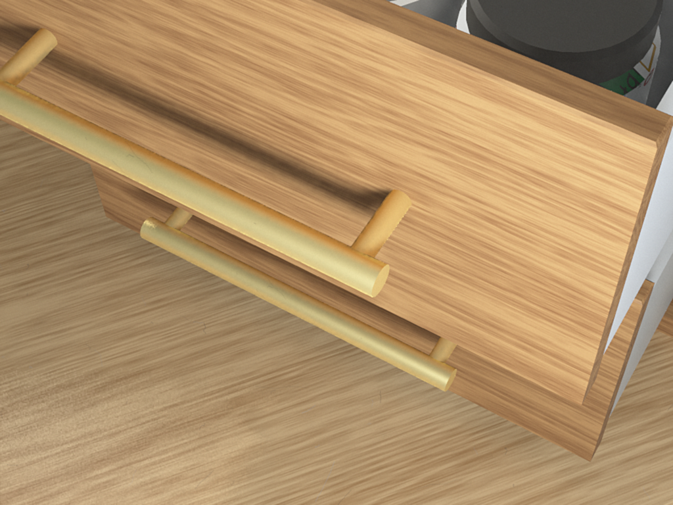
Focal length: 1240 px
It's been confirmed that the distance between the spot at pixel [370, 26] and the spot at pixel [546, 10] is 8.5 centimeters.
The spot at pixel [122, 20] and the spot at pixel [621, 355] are 30.8 centimeters apart.
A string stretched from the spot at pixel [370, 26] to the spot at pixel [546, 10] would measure 8.5 centimeters.
